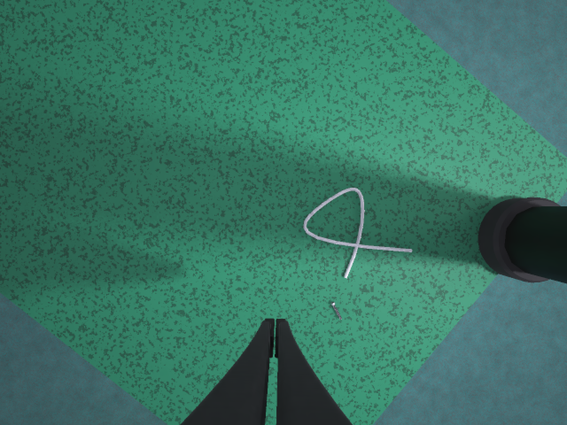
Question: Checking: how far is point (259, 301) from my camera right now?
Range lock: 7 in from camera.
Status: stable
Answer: 7 in

